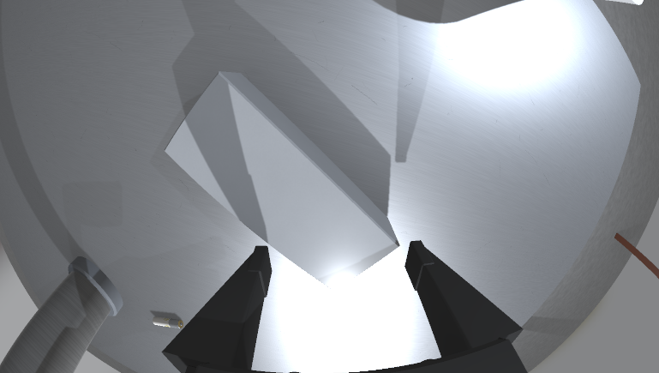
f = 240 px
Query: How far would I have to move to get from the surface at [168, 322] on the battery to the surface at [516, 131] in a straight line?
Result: 14.7 inches
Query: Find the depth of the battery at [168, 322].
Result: 8 inches
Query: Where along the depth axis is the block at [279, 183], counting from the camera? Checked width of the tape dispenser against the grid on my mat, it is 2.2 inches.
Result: 4.4 inches
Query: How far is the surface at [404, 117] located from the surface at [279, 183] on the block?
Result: 3.1 inches
